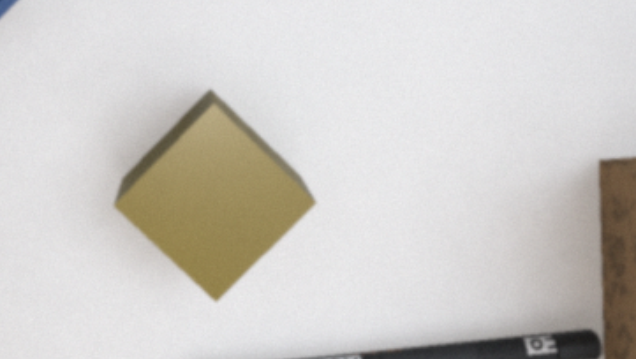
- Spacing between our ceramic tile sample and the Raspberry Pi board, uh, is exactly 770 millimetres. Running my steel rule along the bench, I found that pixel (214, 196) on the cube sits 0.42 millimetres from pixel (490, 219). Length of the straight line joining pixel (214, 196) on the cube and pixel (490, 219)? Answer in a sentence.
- I think there's been a mix-up: it looks like 82 millimetres, not 0.42 millimetres.
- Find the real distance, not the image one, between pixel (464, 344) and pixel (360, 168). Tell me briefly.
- About 54 millimetres apart.
